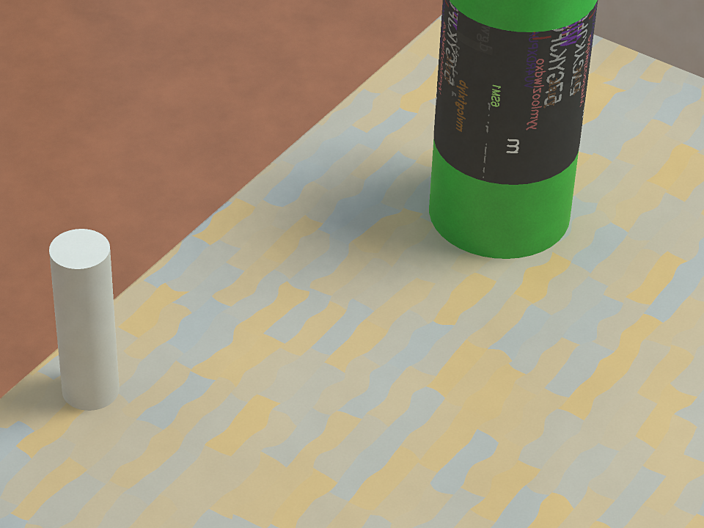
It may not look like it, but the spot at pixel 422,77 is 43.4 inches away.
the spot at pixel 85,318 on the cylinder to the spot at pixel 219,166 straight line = 68.2 inches
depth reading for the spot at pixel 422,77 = 43.4 inches
